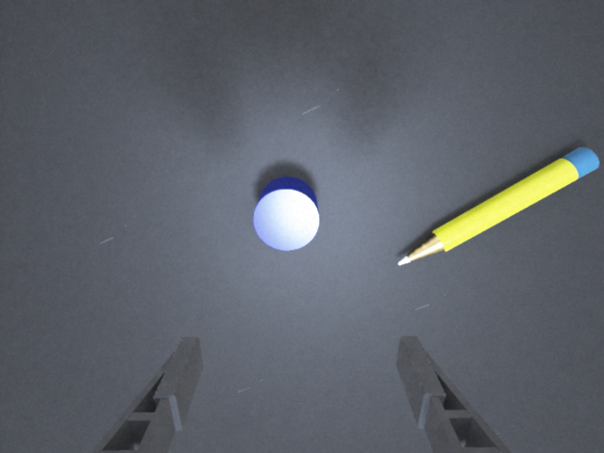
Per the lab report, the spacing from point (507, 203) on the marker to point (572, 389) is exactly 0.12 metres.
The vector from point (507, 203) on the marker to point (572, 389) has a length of 0.12 metres.
